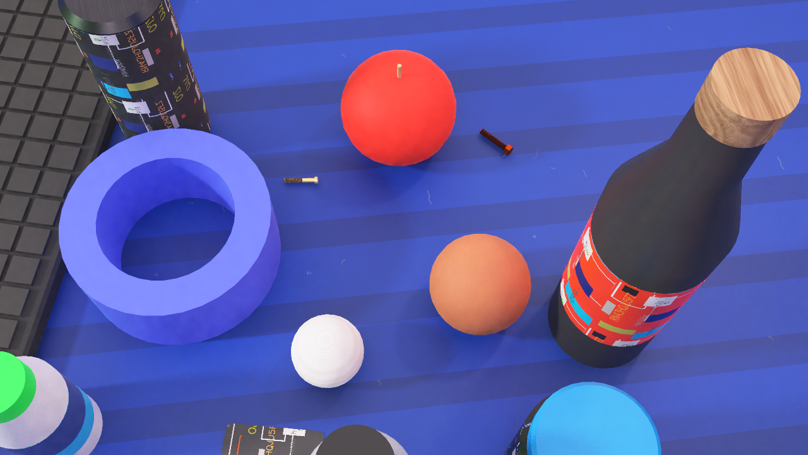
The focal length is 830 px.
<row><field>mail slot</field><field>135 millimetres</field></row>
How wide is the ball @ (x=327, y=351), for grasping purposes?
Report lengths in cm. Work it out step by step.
Distance from the camera ≈ 44.4 cm
Edge pixels: (301, 377), (353, 325)
Apparent span = √((353 − 301)² + (377 − 325)²) = 74 px
Real span = distance from the camera × apparent span / focal length = 44.4 × 74 / 830 = 4.0 cm
